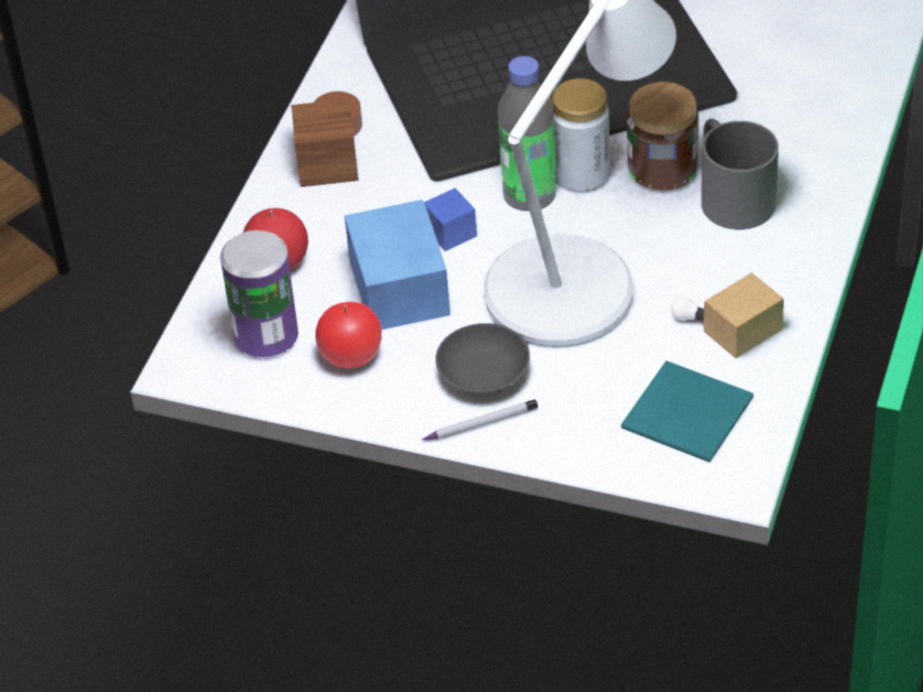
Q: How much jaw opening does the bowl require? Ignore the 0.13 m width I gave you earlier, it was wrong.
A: ~0.09 m
